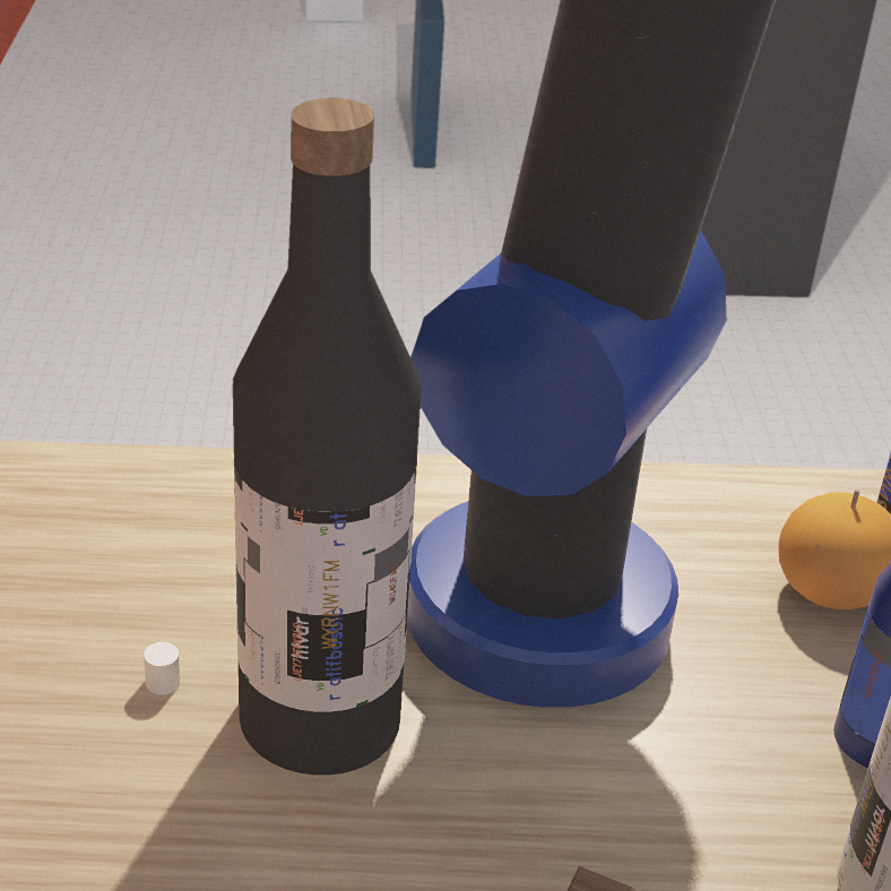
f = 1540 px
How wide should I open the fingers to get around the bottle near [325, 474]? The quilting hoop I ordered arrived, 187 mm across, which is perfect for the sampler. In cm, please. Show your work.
Distance ≈ 61.5 cm
Opposite edges: (233, 437), (417, 437)
Apparent span = 417 - 233 = 184 px
Actual span = distance · apparent span / focal length = 61.5 · 184 / 1540 = 7.3 cm
